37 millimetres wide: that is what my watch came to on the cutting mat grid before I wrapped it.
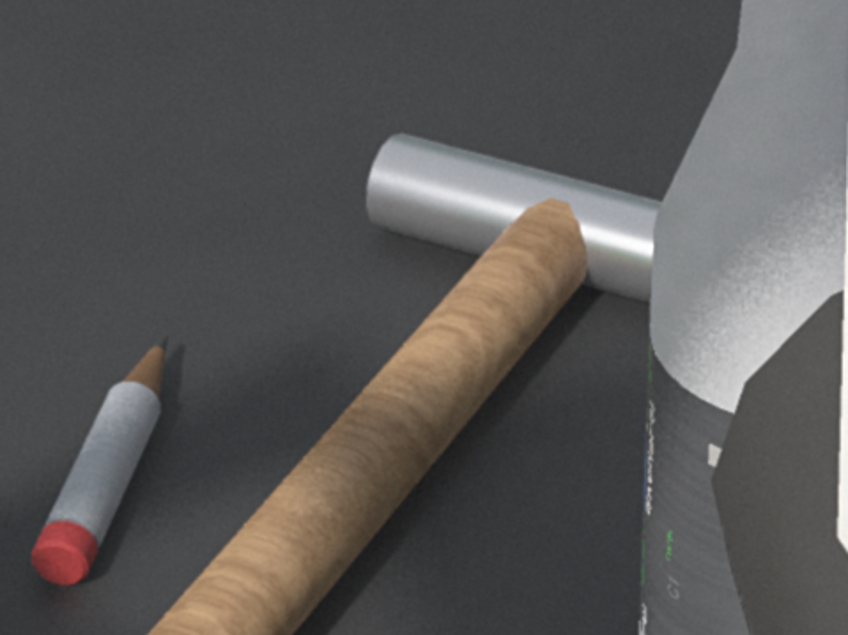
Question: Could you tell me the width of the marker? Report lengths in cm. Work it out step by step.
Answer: Depth: about 66.8 cm
Endpoints: (84, 447), (134, 471)
Span in the image = sqrt((134 - 84)^2 + (471 - 447)^2) = 55 px
Focal length: about 2740 px
Real span = depth * span in the image / focal length = 66.8 * 55 / 2740 = 1.3 cm
